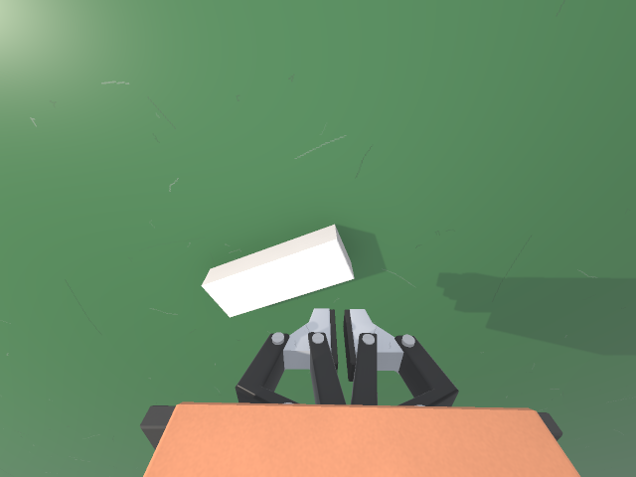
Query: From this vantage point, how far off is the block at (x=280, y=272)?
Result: About 0.15 m
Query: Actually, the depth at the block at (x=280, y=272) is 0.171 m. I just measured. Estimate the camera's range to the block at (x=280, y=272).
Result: 0.171 m
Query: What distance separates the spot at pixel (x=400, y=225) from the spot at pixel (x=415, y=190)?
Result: About 0.026 m
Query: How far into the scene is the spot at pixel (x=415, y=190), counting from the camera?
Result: About 0.162 m
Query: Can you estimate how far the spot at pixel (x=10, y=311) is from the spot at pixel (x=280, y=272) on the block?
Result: About 0.24 m
